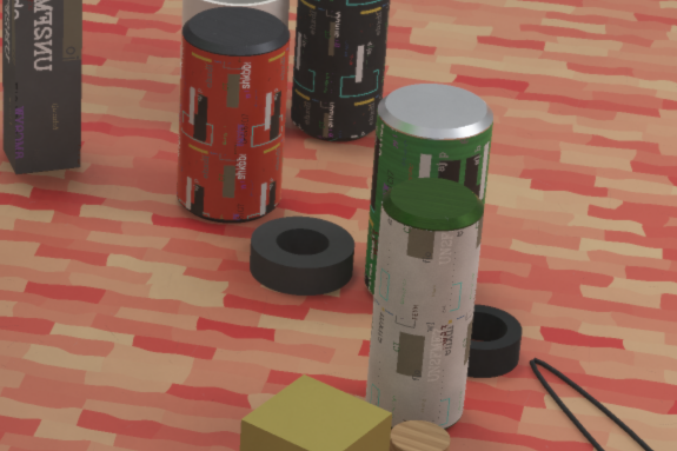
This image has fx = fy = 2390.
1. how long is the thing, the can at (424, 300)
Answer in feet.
Roughly 0.4 feet.
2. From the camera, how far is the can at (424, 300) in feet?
Roughly 4.1 feet.
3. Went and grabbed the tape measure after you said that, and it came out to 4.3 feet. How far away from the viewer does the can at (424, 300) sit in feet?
That's given as 4.3 feet.
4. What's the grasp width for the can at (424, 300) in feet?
0.2 feet wide.
